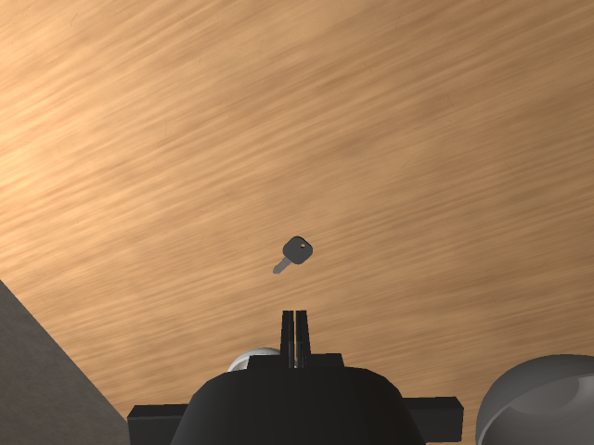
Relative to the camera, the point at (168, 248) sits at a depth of 29cm.
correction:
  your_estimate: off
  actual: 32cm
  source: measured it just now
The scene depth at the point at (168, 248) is 32cm.
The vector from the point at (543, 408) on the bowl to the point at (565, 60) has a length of 38cm.
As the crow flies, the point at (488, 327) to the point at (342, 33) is 32cm.
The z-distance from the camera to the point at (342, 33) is 24cm.
